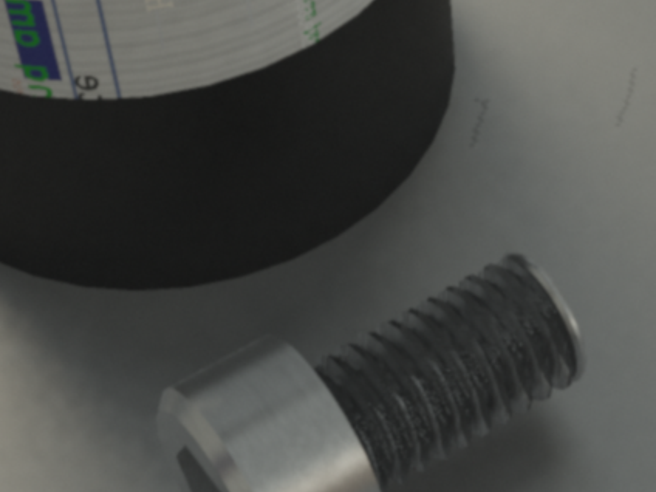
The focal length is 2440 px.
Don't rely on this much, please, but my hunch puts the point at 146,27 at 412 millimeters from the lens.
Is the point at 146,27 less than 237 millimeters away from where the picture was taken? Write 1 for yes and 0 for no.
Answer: 0
